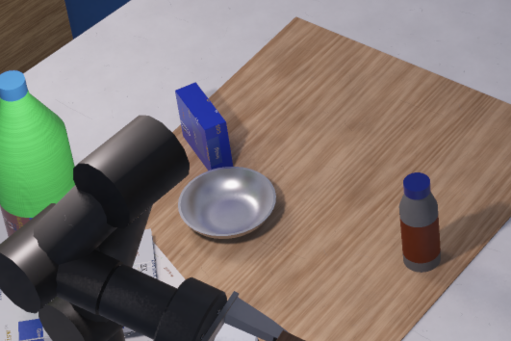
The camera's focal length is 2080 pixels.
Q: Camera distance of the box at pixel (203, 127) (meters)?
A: About 2.44 meters.
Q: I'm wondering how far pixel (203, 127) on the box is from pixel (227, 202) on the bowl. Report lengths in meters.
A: About 0.09 meters.
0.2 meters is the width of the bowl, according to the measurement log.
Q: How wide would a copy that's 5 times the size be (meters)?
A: 1 meter.
